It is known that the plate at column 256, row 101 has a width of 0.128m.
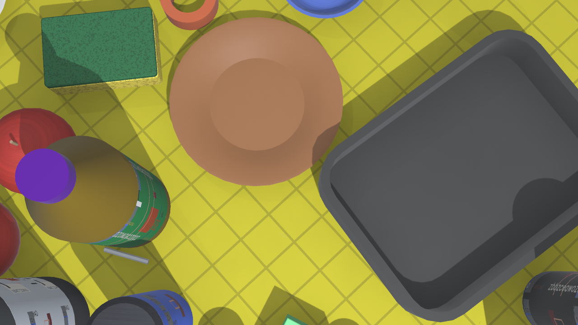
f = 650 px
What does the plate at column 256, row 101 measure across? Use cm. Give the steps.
Real size ≈ 12.8 cm (your figure)
No estimate is needed, so the answer is 12.8 cm.
